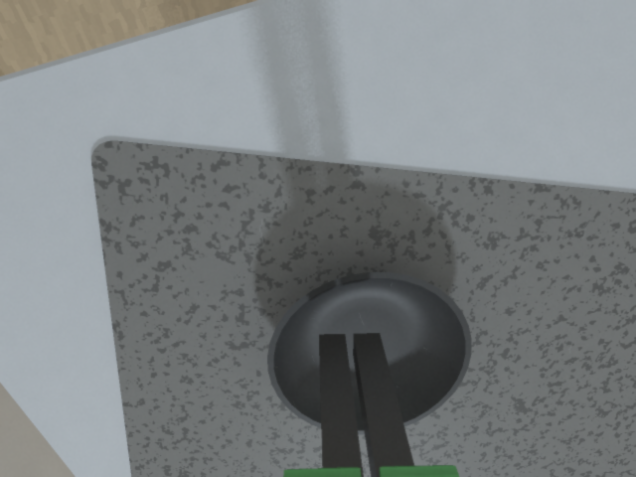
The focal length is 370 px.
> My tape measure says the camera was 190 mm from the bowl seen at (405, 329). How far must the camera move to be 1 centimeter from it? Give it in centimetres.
18 centimeters
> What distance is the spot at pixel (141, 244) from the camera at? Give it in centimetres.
17 centimeters
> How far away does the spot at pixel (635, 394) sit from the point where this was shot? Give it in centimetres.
22.1 centimeters
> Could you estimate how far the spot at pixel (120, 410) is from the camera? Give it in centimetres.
21 centimeters
